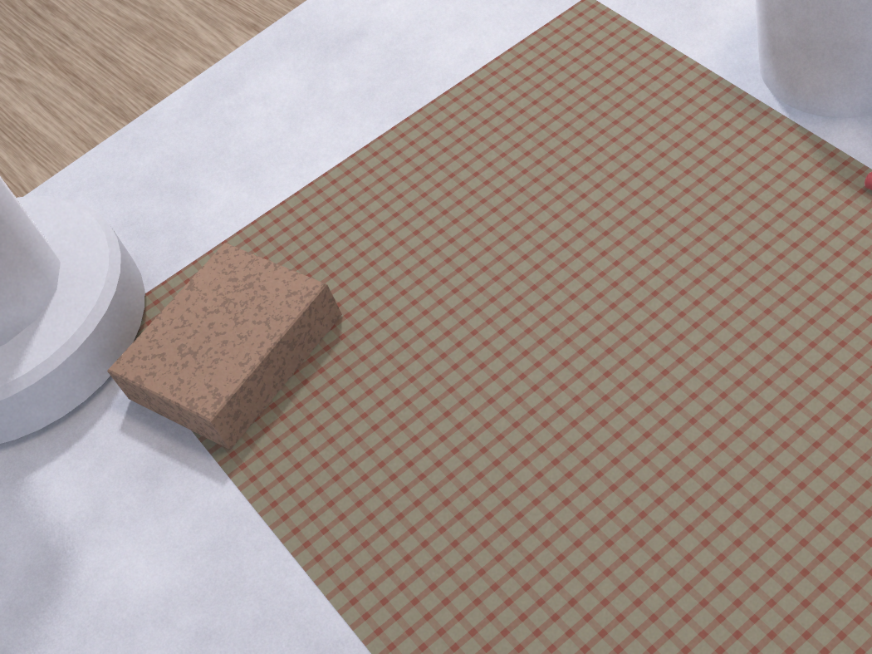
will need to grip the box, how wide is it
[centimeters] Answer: about 8.8 centimeters
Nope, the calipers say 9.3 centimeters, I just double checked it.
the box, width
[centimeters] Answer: 9.3 centimeters
